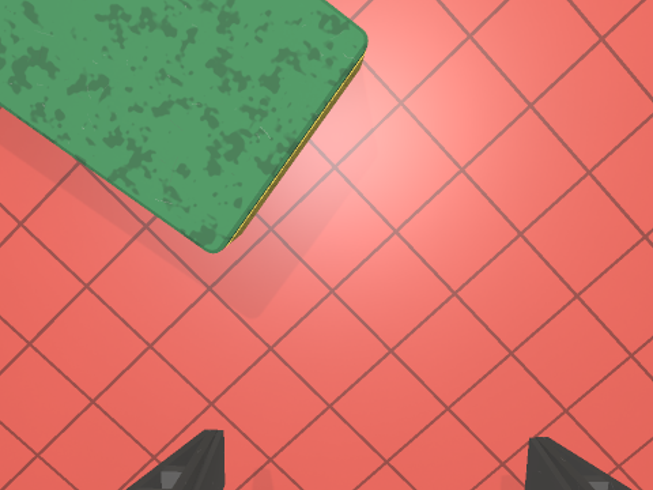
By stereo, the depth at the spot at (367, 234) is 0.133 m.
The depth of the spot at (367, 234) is 0.133 m.
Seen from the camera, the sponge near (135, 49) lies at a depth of 0.102 m.
